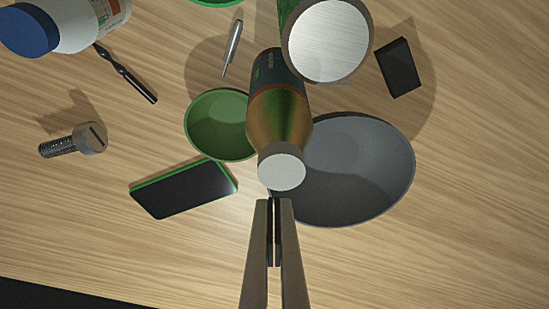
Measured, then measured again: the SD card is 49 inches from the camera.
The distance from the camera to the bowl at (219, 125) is 13.7 inches.
